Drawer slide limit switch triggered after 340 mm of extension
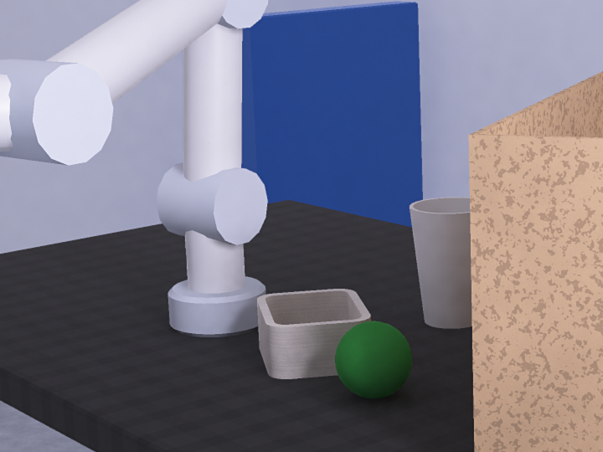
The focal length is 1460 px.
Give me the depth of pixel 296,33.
Roughly 3097 mm.
